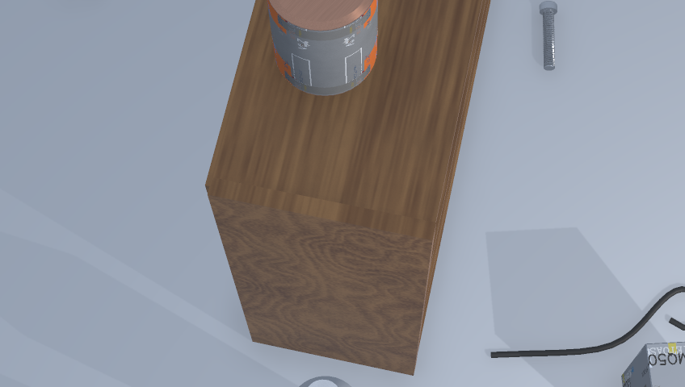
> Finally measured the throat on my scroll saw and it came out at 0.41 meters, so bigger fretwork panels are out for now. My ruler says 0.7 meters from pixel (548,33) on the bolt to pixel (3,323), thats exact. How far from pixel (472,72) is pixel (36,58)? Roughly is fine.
I get 0.5 meters.
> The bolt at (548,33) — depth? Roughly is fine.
The depth is 1.6 meters.
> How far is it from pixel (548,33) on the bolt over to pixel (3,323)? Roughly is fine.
I get 0.7 meters.
